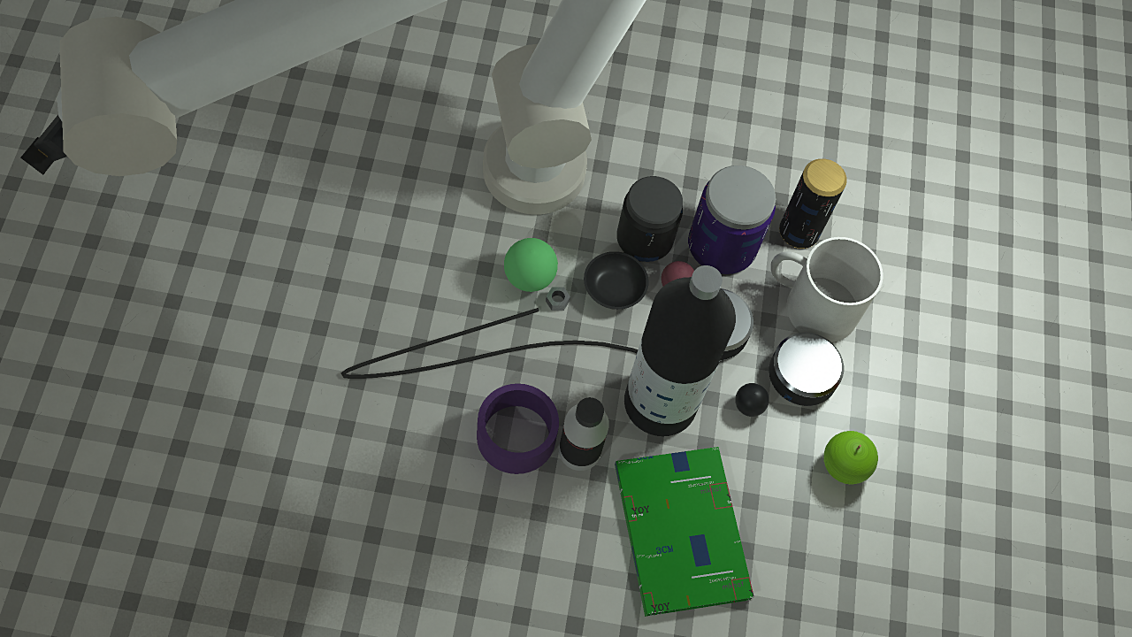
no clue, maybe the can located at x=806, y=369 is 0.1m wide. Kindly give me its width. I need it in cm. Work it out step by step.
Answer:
Distance from the camera ≈ 155.2 cm
Opposite edges: (776, 349), (835, 388)
Span in the image = √((835 - 776)² + (388 - 349)²) = 71 px
Focal length ≈ 1310 px
Real span = distance from the camera · span in the image / focal length = 155.2 · 71 / 1310 = 8.4 cm
